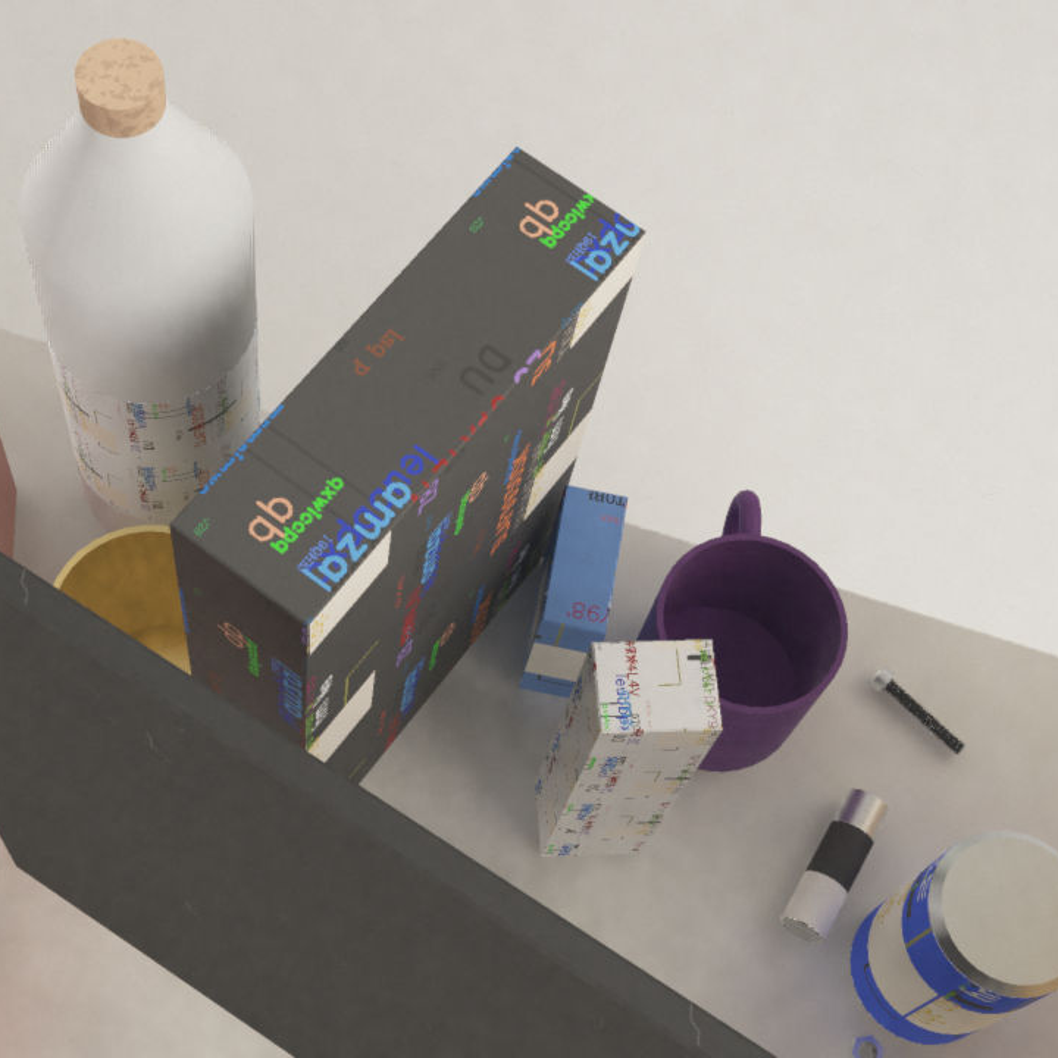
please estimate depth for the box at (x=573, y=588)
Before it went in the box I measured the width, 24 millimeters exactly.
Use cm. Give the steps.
True span ≈ 2.4 cm, as given
Edge pixels: (539, 586), (610, 599)
Apparent span = √((610 - 539)² + (599 - 586)²) = 72 px
Focal length ≈ 1880 px
Distance from the camera = focal length × true span / apparent span = 1880 × 2.4 / 72 = 62.7 cm
